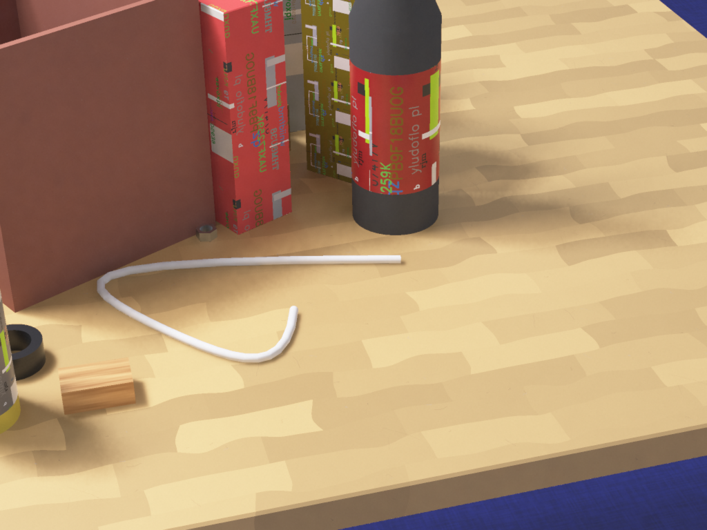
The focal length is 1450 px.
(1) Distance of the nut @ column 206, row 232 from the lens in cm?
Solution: 123.7 centimeters
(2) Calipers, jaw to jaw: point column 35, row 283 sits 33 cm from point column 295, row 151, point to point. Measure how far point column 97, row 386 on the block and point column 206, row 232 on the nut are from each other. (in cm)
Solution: 24.3 centimeters
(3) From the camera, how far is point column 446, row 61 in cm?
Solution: 157.2 centimeters
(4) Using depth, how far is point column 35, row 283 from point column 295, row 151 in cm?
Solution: 33 centimeters
